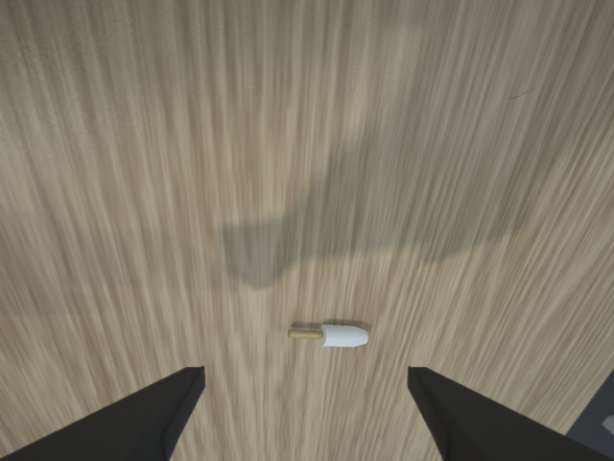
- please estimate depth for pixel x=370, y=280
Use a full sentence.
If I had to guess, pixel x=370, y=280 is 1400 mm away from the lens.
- The camera is separated from pixel x=370, y=280 by 160 mm.
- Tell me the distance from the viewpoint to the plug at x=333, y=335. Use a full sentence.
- The distance from the camera to the plug at x=333, y=335 is 159 mm.
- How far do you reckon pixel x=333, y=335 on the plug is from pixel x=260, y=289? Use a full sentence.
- The Euclidean distance from pixel x=333, y=335 on the plug to pixel x=260, y=289 measures 44 mm.
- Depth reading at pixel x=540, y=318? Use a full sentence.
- Measured from the camera, pixel x=540, y=318 is 211 mm away.
